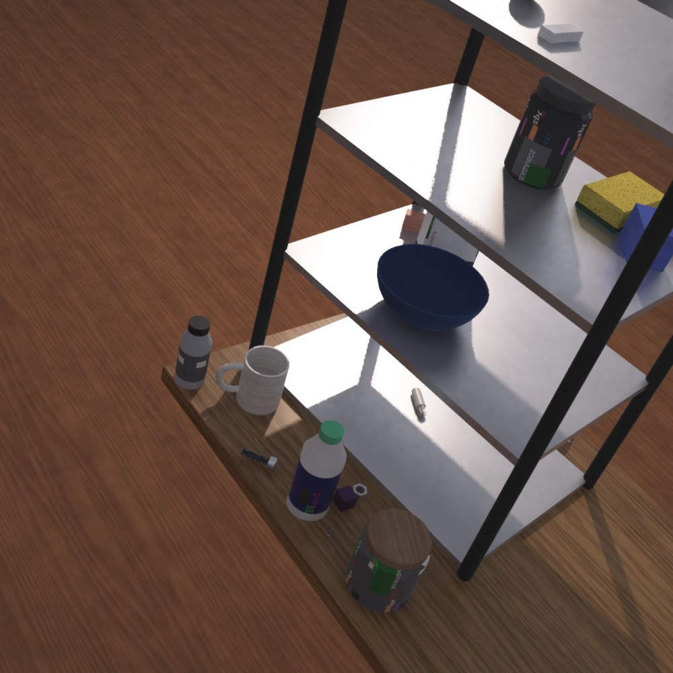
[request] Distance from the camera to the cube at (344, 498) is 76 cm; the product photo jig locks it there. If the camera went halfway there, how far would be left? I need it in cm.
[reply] That would be 38 cm.
